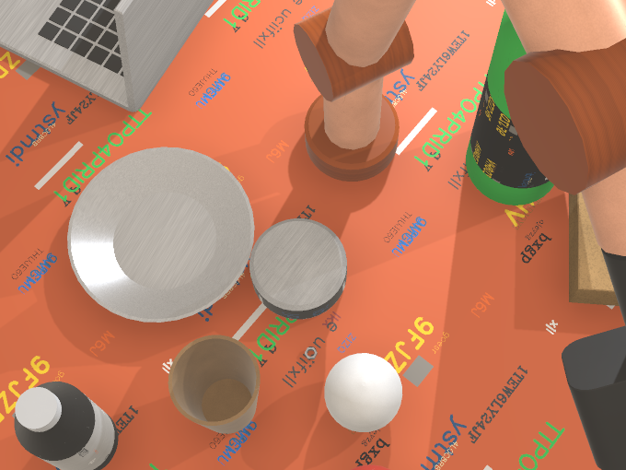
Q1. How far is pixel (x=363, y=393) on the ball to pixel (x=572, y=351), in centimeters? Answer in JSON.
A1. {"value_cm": 31}

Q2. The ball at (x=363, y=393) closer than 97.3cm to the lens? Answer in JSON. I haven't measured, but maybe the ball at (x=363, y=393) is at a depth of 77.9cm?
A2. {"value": true}

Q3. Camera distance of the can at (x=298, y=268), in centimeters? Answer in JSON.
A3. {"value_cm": 88.9}

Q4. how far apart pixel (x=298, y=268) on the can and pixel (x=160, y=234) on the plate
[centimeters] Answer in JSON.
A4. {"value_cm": 13.8}

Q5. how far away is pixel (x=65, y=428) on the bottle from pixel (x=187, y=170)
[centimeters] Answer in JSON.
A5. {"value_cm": 28.2}

